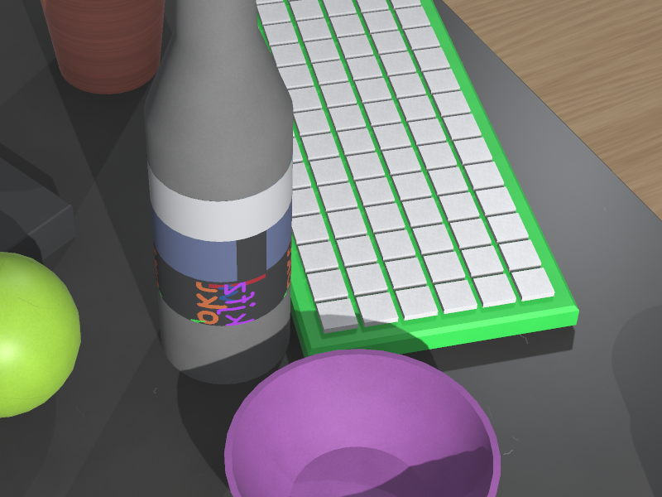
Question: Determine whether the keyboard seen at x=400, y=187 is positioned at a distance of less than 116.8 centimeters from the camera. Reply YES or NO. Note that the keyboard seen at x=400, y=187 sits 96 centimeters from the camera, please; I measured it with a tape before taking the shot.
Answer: YES

